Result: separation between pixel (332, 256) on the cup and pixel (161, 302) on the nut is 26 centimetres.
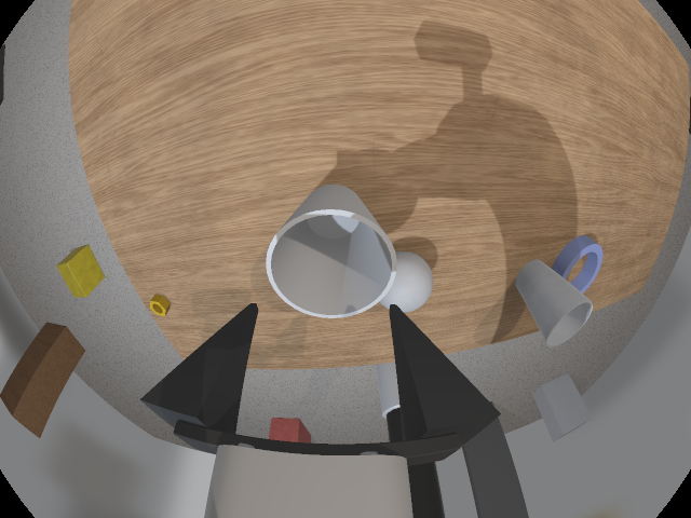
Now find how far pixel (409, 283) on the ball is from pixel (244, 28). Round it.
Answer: around 27 centimetres
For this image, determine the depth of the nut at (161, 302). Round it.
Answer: around 28 centimetres
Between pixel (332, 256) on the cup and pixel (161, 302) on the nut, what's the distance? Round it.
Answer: 26 centimetres
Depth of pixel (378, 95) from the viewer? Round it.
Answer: around 18 centimetres
